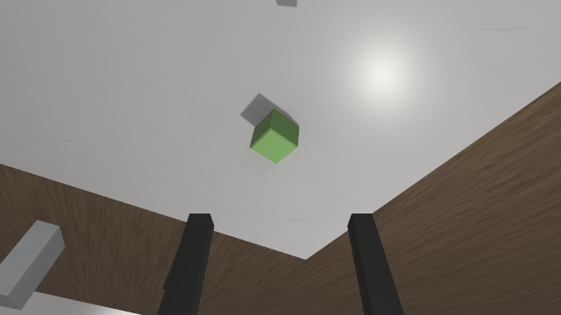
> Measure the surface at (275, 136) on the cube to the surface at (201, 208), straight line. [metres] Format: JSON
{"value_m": 0.19}
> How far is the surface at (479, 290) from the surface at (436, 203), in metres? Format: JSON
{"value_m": 1.29}
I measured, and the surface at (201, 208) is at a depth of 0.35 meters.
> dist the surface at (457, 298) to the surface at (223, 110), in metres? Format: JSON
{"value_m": 2.82}
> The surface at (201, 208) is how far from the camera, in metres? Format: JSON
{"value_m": 0.35}
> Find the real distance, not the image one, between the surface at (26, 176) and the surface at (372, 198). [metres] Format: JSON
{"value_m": 2.06}
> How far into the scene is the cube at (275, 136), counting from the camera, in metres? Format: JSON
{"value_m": 0.21}
